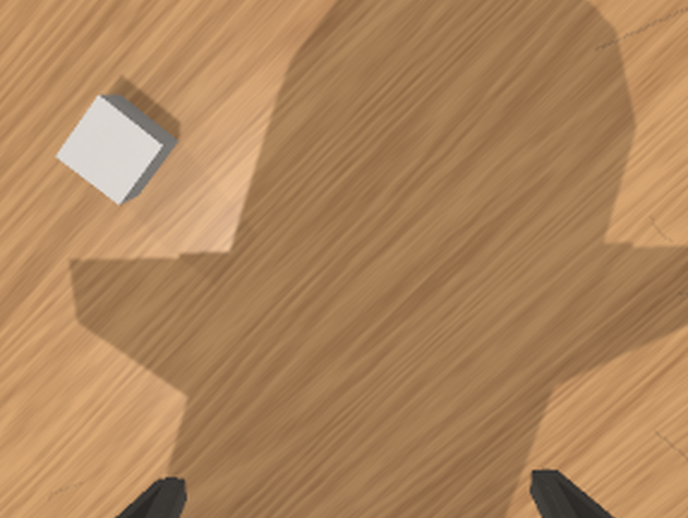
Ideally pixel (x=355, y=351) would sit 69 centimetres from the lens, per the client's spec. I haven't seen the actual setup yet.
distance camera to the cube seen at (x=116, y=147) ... 18 centimetres
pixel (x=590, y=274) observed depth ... 20 centimetres
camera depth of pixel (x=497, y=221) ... 20 centimetres
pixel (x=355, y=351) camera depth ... 20 centimetres
